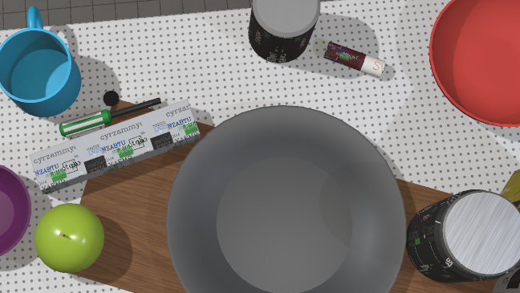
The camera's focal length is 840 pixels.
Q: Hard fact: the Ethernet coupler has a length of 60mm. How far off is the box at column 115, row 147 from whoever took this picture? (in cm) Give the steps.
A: Real span ≈ 18.8 cm
Opposite edges: (35, 175), (194, 119)
Apparent span = √((194 - 35)² + (175 - 119)²) = 169 px
Depth = focal length · real span / apparent span = 840 · 18.8 / 169 = 93.4 cm
